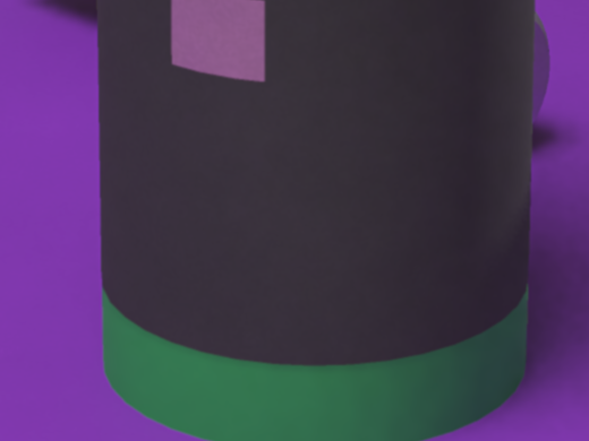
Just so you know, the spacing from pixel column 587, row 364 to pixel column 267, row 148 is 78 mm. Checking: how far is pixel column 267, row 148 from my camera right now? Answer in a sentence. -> The camera is 730 mm from pixel column 267, row 148.
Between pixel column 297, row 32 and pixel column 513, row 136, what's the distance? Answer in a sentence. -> I get 45 mm.
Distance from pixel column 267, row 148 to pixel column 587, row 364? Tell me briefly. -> Using the given value, 78 mm.
